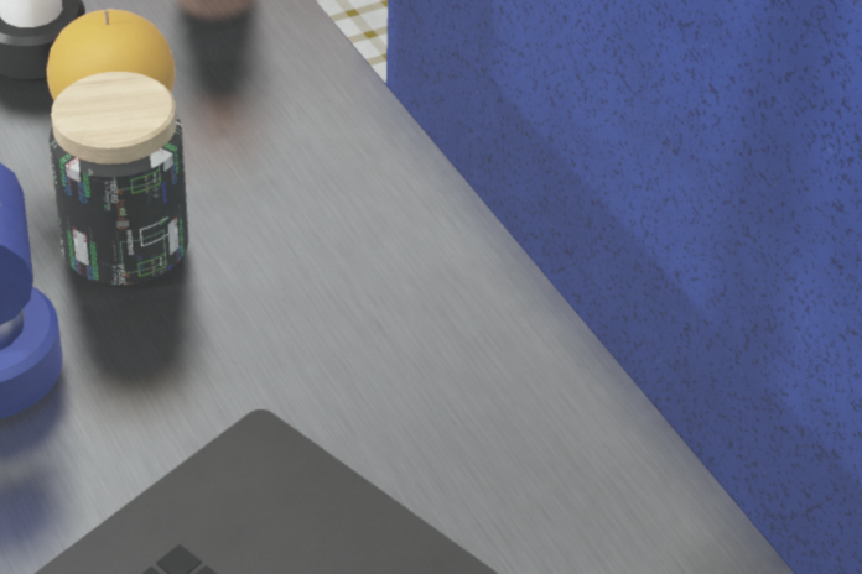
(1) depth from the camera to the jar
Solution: The depth is 43 in.
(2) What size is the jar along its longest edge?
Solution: Roughly 5 in at its longest.
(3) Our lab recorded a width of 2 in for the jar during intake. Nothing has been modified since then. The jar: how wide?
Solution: 2 in
